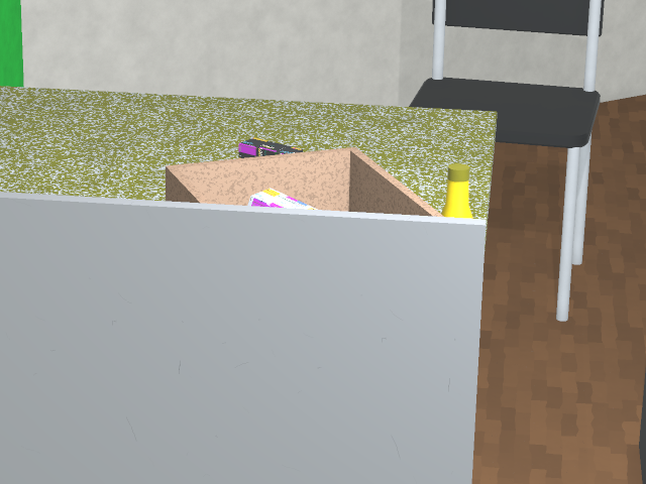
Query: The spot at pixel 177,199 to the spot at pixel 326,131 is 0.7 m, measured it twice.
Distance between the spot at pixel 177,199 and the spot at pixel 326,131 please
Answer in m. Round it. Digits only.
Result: 0.7
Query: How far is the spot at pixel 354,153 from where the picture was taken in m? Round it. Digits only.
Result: 2.4
